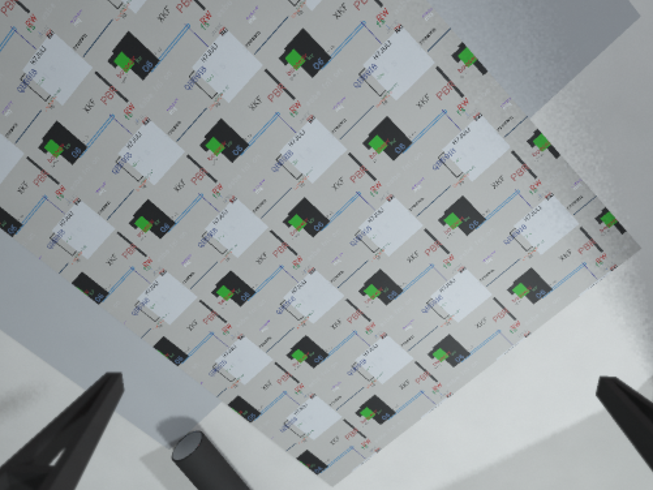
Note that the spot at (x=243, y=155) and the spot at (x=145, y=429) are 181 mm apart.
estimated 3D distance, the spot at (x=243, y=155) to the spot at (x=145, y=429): 181 mm.
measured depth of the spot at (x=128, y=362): 308 mm.
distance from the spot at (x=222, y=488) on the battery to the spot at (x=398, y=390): 119 mm.
